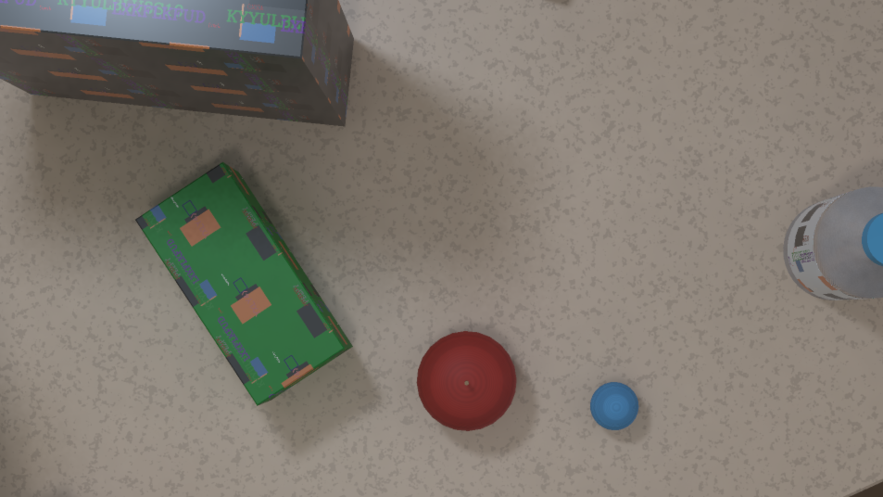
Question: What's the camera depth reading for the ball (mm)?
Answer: 1064 mm

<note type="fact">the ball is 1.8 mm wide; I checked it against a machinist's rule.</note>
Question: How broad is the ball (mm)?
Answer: Roughly 29 mm. The 1.8 mm figure must have the wrong number or unit.

